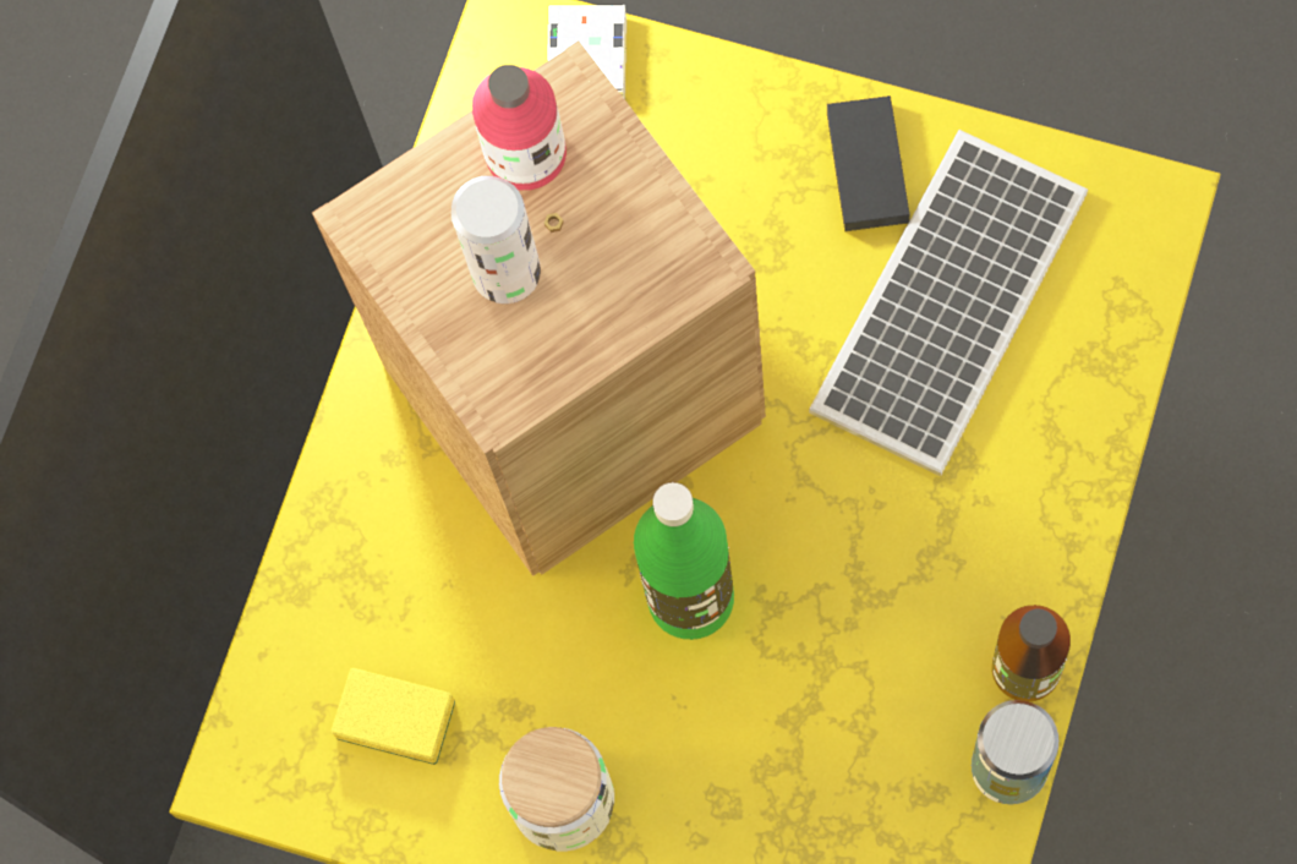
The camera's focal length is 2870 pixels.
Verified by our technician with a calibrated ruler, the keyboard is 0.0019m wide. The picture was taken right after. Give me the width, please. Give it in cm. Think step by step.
0.0019m can't be right, so I'll go by the picture.
Depth ≈ 256.8 cm
Edge pixels: (885, 268), (1013, 334)
Size in the image = √((1013 − 885)² + (334 − 268)²) = 144 px
Physical size = depth × size in the image / focal length = 256.8 × 144 / 2870 = 12.9 cm
